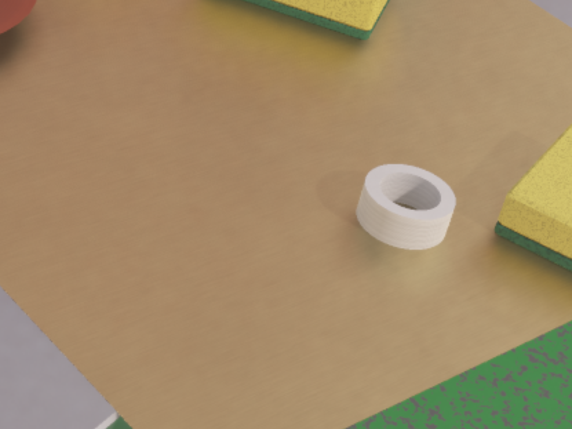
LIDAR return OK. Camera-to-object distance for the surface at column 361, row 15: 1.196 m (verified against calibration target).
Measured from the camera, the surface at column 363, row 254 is 0.985 m away.
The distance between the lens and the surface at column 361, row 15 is 1.196 m.
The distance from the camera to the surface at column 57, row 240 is 0.93 m.
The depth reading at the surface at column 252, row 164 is 1.039 m.
